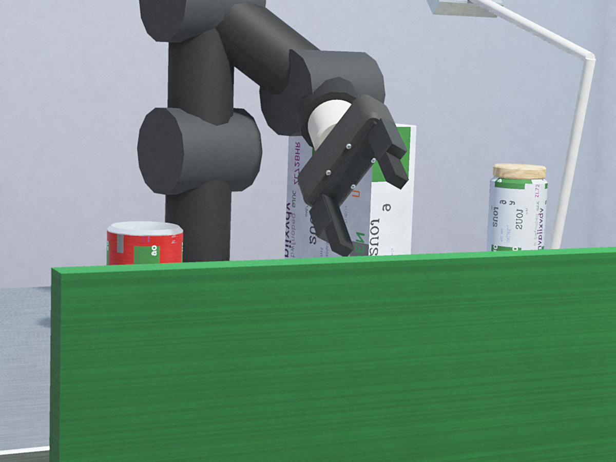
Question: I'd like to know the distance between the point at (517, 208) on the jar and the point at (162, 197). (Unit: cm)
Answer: About 249.9 cm.

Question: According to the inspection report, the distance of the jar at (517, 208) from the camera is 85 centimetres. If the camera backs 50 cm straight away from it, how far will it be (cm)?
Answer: That comes to 135 cm.

